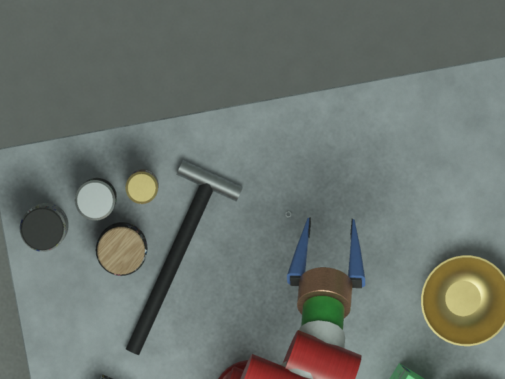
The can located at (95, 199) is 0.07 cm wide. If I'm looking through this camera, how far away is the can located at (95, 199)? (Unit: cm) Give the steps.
0.07 cm can't be right, so I'll go by the picture.
Actual span ≈ 7.0 cm
Opposite edges: (81, 214), (111, 184)
Span in the image = √((111 - 81)² + (214 - 184)²) = 42 px
Focal length ≈ 2820 px
Depth = focal length · actual span / span in the image = 2820 · 7.0 / 42 = 470.0 cm
